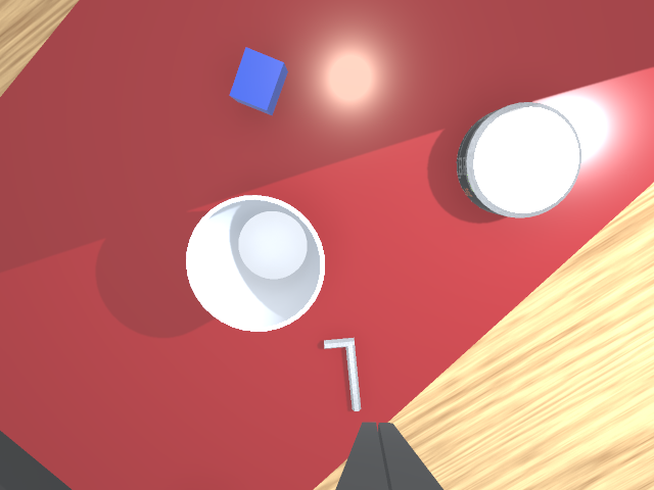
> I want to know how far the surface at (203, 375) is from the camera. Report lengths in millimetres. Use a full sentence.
The depth at the surface at (203, 375) is 385 mm.
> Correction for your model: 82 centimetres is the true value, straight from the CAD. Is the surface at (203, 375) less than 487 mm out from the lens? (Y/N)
N
